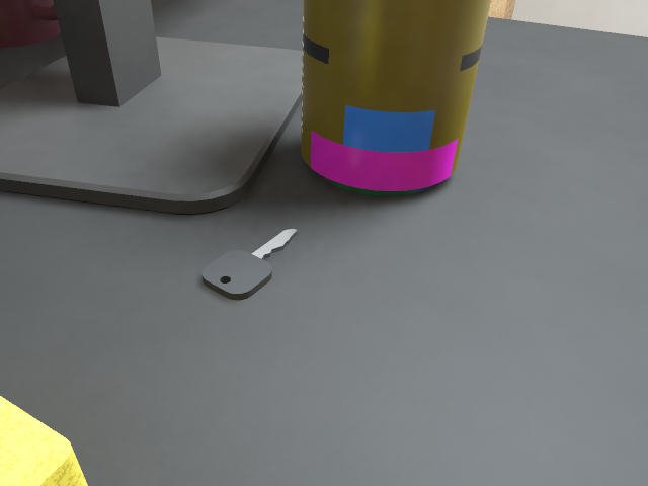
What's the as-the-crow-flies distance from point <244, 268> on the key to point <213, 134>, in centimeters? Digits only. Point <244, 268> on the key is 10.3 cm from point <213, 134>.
10.3

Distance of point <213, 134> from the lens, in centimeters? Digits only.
26.8

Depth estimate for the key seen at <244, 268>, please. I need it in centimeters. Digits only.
19.2

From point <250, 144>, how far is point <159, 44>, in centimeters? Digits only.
18.4

